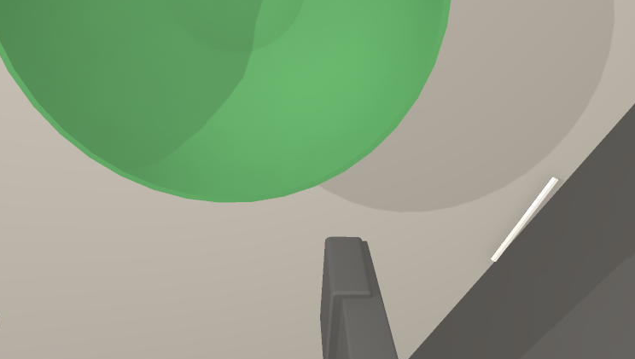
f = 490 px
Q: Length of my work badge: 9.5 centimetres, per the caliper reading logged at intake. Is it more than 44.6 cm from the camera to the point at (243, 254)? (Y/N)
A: N
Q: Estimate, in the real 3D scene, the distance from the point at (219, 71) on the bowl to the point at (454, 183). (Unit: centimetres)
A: 17.2
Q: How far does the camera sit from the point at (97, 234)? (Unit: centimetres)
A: 34.1
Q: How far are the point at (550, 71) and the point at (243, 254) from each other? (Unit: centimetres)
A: 23.5
